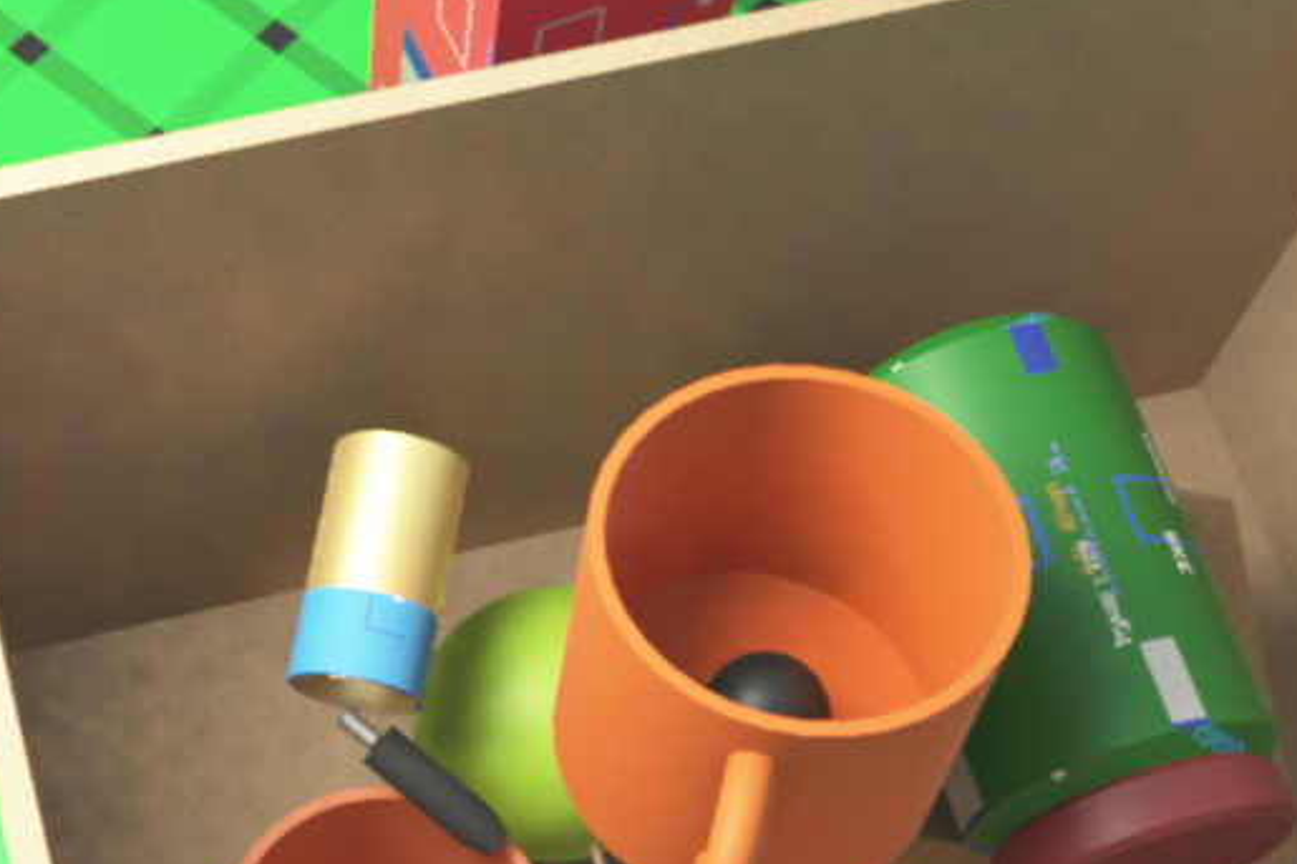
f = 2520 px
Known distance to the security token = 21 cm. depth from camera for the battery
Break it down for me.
Real span ≈ 6.5 cm
Opposite edges: (352, 706), (405, 437)
Span in pixels = √((405 − 352)² + (706 − 437)²) = 274 px
Distance = focal length × real span / span in pixels = 2520 × 6.5 / 274 = 59.8 cm
